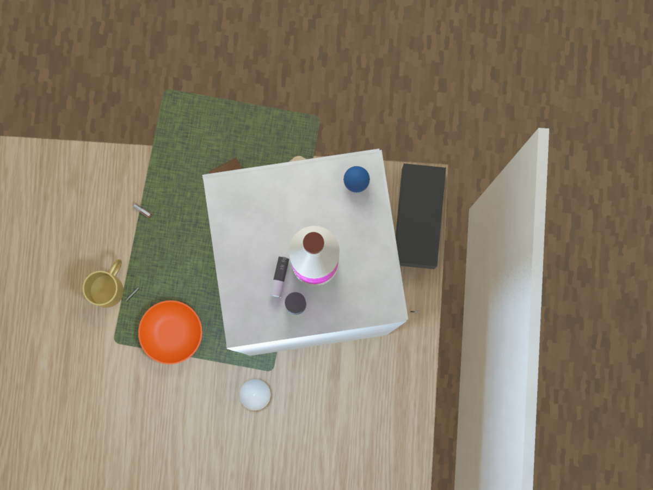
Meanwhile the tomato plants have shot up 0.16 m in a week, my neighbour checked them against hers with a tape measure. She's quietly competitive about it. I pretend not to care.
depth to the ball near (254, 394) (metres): 2.51
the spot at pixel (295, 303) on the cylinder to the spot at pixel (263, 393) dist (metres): 0.64
